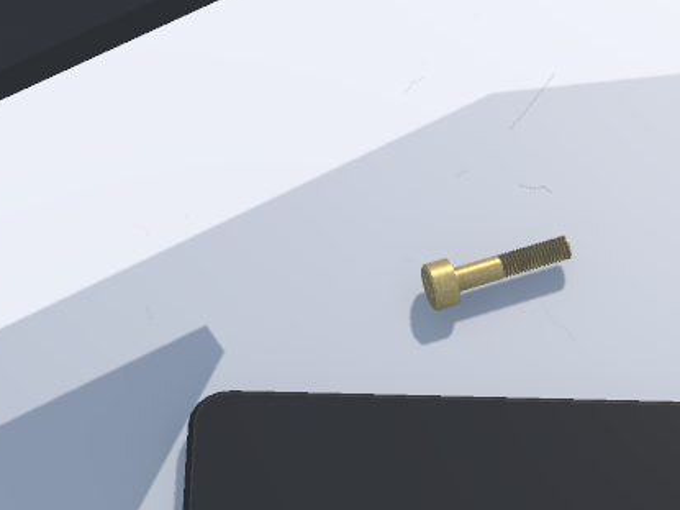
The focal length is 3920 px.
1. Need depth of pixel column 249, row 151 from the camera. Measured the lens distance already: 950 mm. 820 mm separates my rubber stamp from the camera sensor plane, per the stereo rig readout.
Based on your figure, 950 mm.
